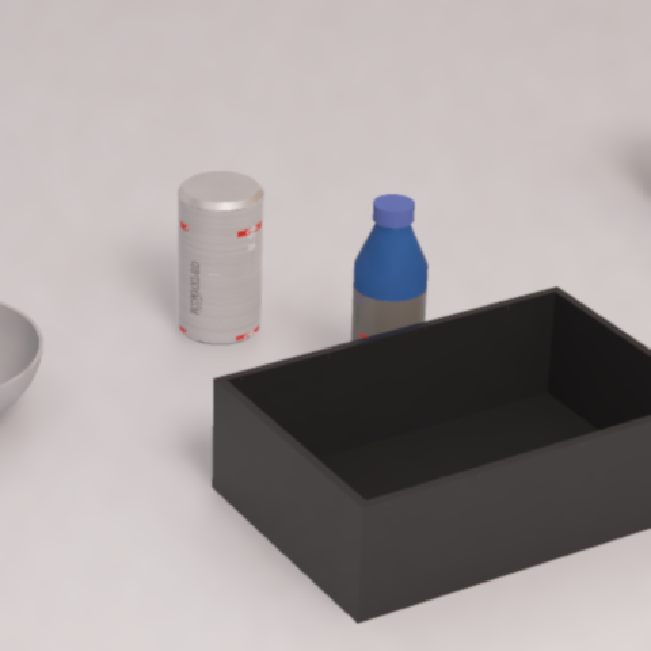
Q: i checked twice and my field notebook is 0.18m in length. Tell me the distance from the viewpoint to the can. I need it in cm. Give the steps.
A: Physical size ≈ 13.4 cm
Edges: (219, 345), (221, 171)
Size in the image = √((221 − 219)² + (345 − 171)²) = 174 px
Focal length ≈ 2620 px
Depth = focal length × physical size / size in the image = 2620 × 13.4 / 174 = 201.8 cm
